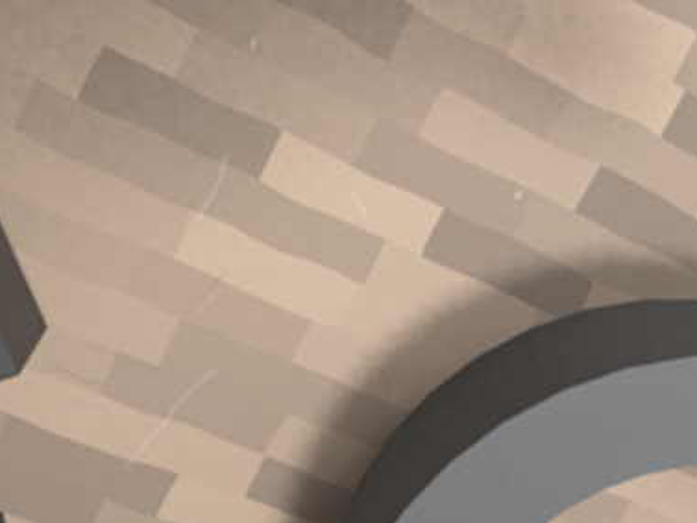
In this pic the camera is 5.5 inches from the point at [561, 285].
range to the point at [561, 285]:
5.5 inches.
